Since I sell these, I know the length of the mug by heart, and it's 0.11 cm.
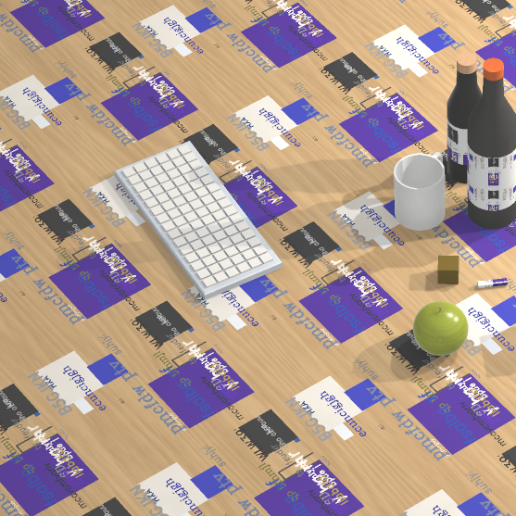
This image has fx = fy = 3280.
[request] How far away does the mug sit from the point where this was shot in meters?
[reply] Roughly 4.86 meters.
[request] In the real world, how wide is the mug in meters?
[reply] My estimate is 0.07 meters.
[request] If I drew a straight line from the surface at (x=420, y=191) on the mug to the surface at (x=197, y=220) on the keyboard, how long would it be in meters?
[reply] Around 0.34 meters, point to point.
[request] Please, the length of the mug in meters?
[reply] It looks closer to 0.11 meters, so I'd double-check that 0.11 cm.
